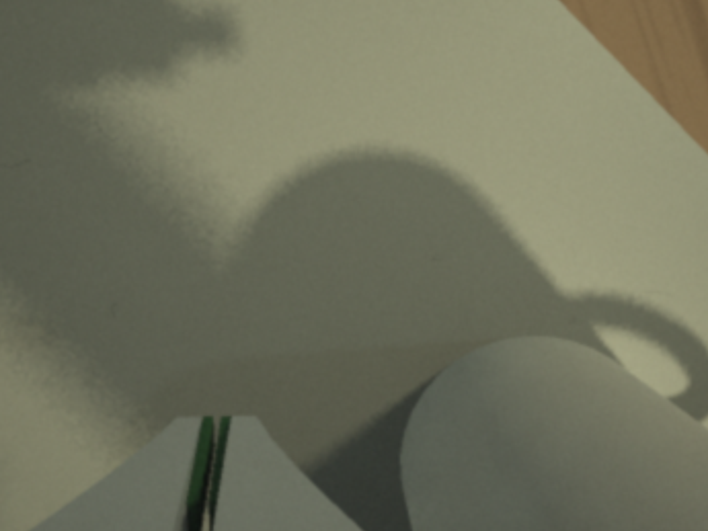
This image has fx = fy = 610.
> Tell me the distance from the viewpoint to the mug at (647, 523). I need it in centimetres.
Around 11.6 centimeters.
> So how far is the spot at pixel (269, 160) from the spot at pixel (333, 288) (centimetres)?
Around 4.7 centimeters.
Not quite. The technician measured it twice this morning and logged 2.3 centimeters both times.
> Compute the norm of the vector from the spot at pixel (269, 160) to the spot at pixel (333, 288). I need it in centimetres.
2.3 centimeters.
